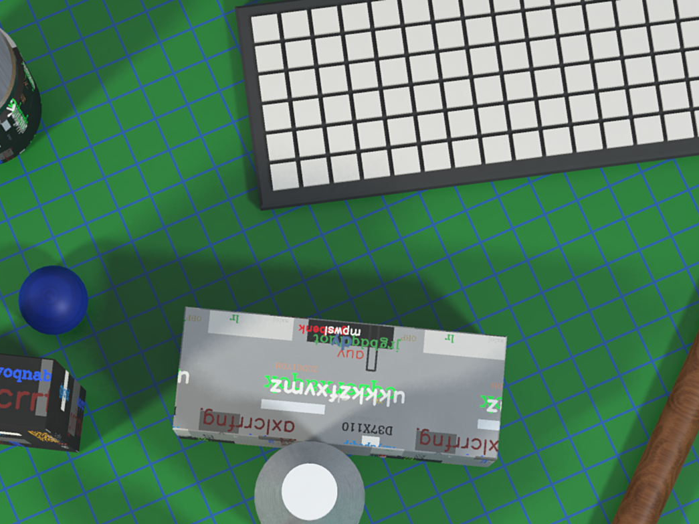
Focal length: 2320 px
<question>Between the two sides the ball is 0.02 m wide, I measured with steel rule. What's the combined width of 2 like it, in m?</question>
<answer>0.04</answer>
